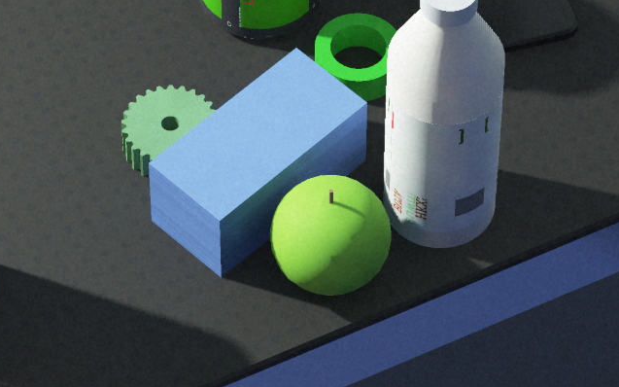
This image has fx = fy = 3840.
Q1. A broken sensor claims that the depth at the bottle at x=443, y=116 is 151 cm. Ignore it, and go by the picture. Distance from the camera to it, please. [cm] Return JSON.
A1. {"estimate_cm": 202}

